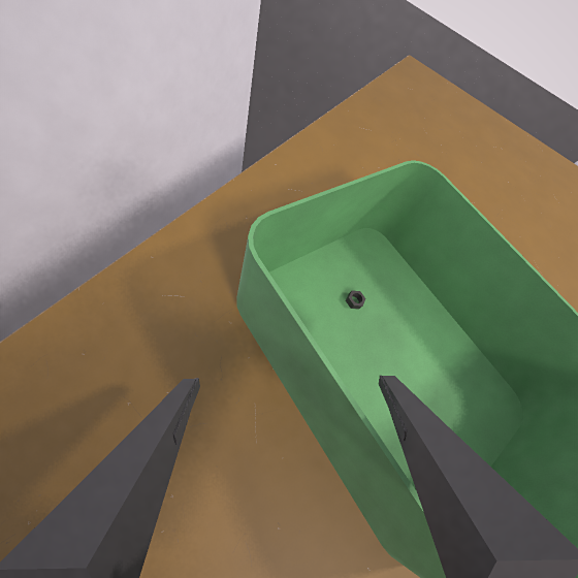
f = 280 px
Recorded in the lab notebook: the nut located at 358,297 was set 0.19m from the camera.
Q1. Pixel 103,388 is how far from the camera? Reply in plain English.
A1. Along the camera's viewing axis, pixel 103,388 is 0.137m out.

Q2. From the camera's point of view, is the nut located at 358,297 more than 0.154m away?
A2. yep

